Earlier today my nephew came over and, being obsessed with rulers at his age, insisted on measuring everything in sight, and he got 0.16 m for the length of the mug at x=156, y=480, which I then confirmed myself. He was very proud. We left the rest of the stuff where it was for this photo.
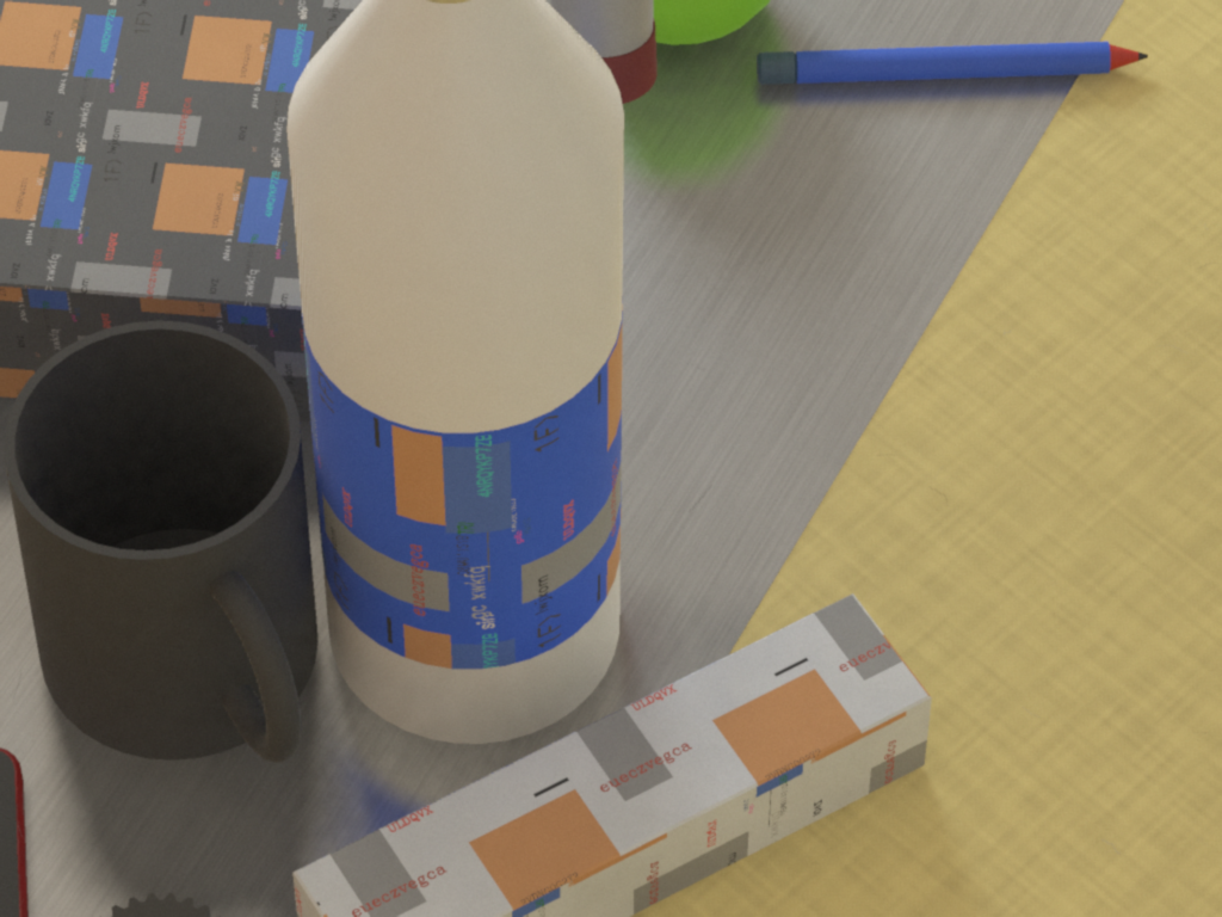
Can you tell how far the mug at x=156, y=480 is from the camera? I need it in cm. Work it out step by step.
Real size ≈ 16.0 cm, as given
Endpoints: (142, 323), (179, 758)
Size in pixels = √((179 − 142)² + (758 − 323)²) = 437 px
Focal length ≈ 4610 px
Distance from the camera = focal length × real size ÷ size in pixels = 4610 × 16.0 ÷ 437 = 168.8 cm
